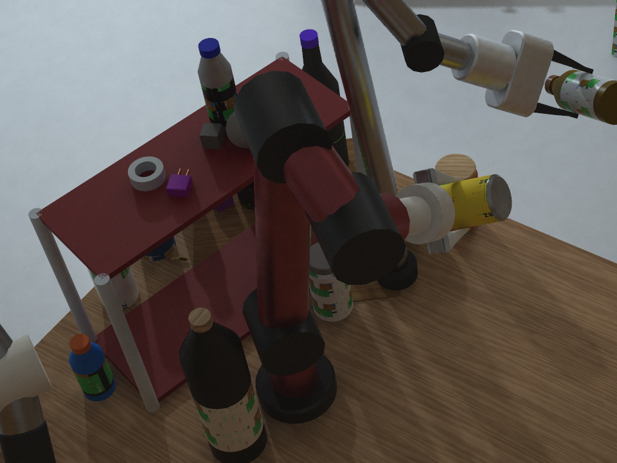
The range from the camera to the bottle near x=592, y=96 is 1.6 metres.
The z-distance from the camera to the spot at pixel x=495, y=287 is 1.9 metres.
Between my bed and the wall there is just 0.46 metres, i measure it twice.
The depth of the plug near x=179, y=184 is 1.7 metres.
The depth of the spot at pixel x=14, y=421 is 1.5 metres.
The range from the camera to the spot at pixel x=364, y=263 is 1.4 metres.
